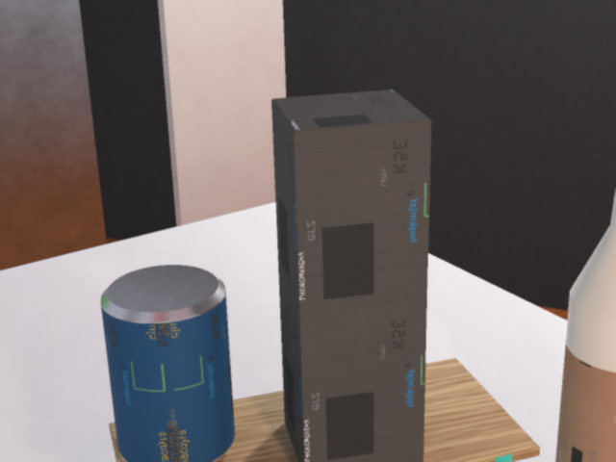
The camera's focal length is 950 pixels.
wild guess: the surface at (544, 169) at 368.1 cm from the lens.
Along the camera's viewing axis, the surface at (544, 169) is 273.4 cm out.
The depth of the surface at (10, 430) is 84.5 cm.
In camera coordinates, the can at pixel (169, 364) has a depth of 54.4 cm.
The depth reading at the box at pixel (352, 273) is 51.9 cm.
